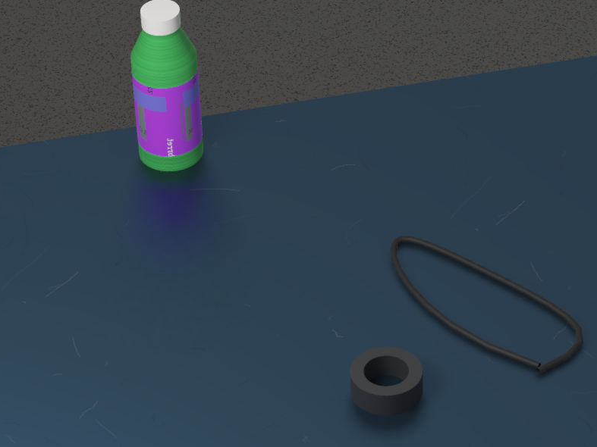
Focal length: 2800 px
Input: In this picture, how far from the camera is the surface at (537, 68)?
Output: Around 228 cm.
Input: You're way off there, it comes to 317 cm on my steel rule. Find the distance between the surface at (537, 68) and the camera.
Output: According to the information above, 317 cm.
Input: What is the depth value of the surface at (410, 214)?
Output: That's 298 cm.
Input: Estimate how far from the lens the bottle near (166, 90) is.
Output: Depth: 298 cm.
